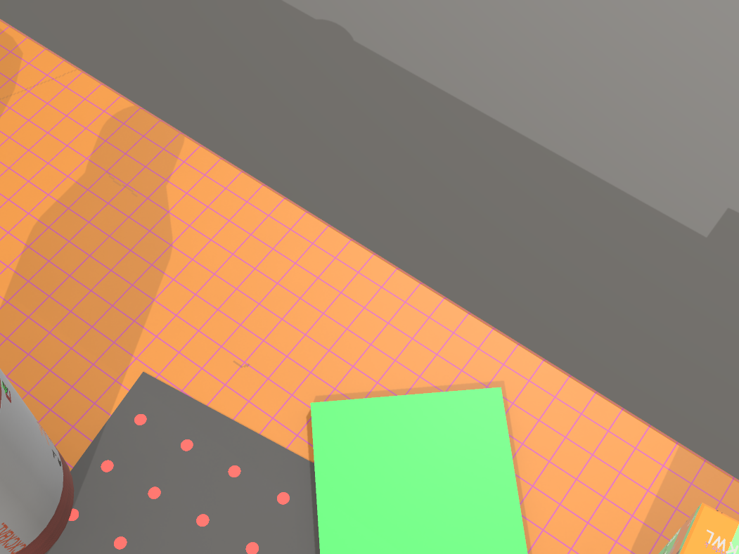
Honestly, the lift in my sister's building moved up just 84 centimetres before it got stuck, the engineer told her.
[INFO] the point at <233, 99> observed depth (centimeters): 99.9
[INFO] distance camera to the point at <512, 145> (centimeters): 78.1
